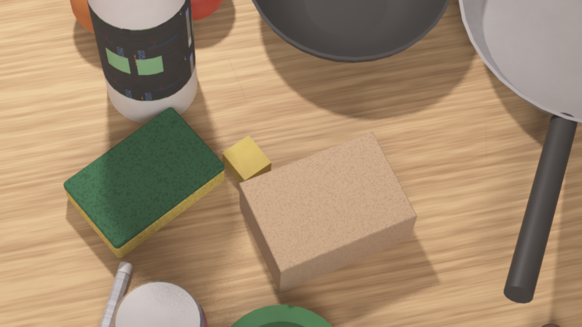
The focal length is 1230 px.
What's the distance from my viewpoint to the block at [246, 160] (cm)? 98.5
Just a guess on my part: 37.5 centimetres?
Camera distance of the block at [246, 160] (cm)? 98.5
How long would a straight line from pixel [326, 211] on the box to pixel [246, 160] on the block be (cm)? 8.9
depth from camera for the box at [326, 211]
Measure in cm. 93.6
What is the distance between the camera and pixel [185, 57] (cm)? 95.7
